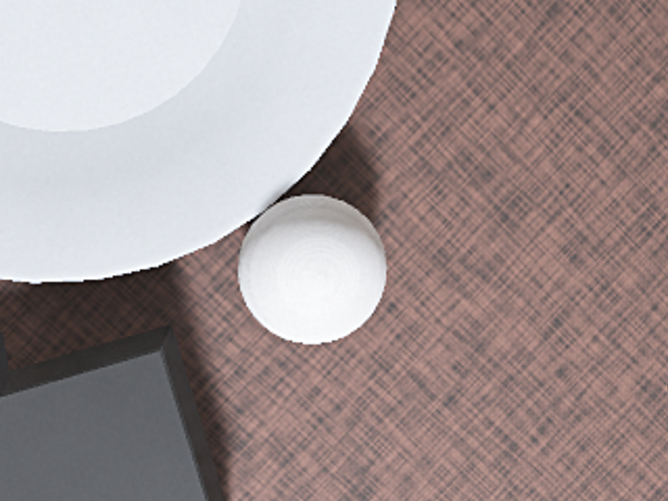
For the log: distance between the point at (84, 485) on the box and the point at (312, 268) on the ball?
87 mm
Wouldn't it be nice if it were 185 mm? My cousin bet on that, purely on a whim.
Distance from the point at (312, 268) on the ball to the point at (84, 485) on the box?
87 mm
